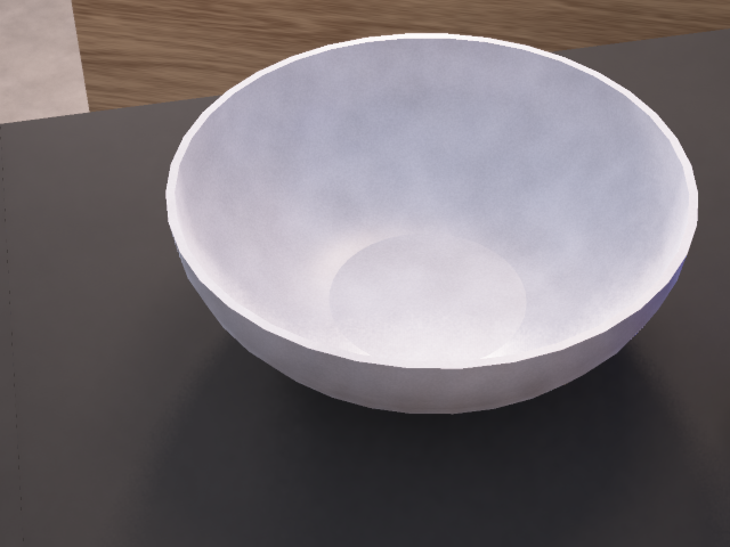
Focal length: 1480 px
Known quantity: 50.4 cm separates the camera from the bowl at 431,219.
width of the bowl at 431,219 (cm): 15.2
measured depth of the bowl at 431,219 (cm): 50.4
